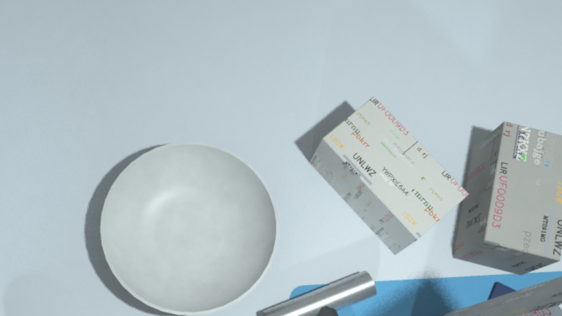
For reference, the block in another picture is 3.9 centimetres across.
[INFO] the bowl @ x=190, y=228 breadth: 17.3 centimetres
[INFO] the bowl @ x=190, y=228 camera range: 70.6 centimetres
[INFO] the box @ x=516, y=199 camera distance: 63.9 centimetres
